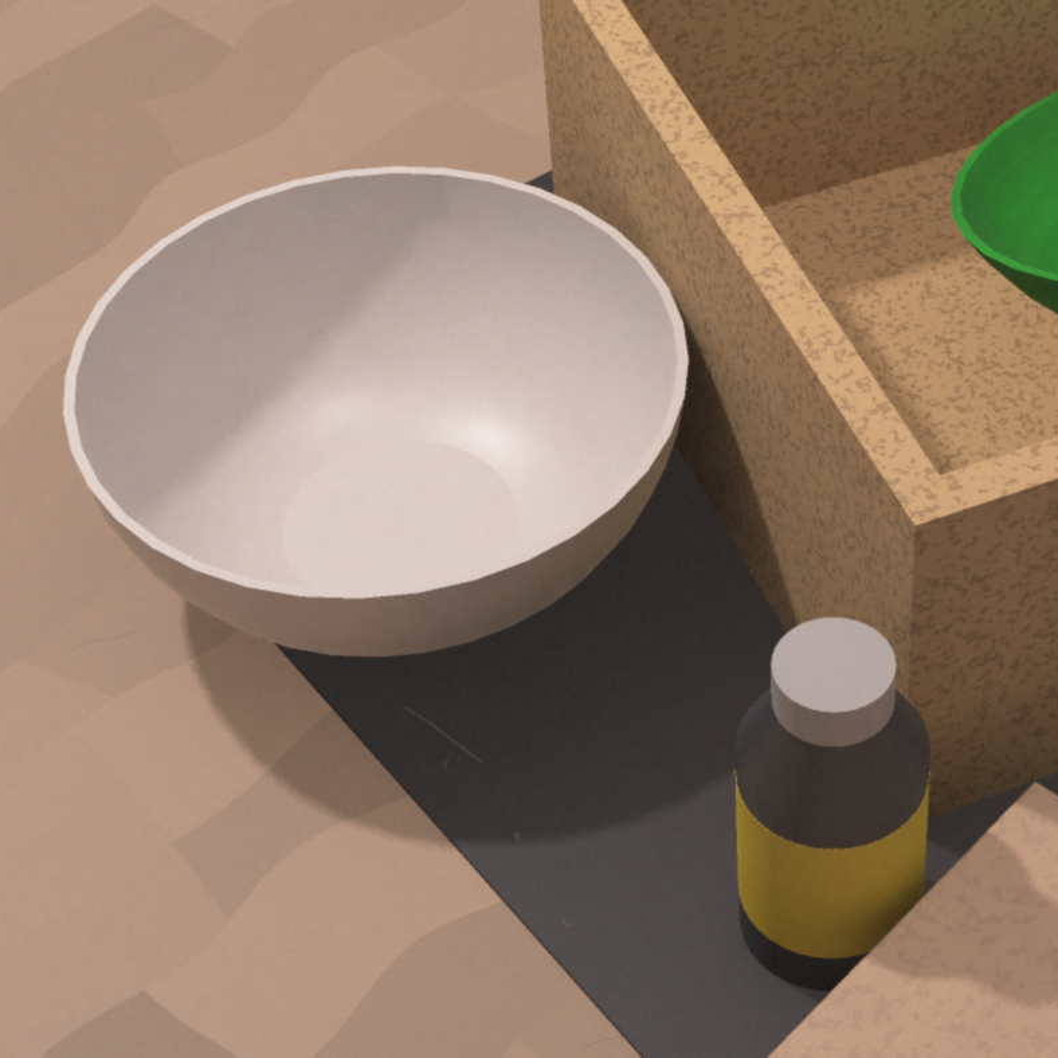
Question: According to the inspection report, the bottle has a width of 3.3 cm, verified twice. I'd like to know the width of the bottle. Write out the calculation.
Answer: Physical size ≈ 3.3 cm (from the question)
No estimate is needed, so the answer is 3.3 cm.
